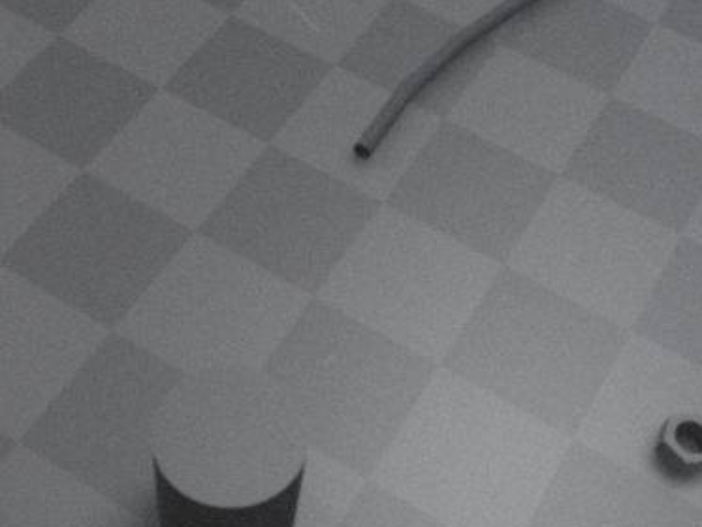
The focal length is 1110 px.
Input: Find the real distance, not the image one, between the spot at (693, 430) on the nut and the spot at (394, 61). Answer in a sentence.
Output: It comes to 5.6 inches.
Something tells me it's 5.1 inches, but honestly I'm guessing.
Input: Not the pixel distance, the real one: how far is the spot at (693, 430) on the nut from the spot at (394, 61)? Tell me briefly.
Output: Just about 5.6 inches.
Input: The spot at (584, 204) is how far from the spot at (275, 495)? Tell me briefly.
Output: Looks like 5.7 inches.
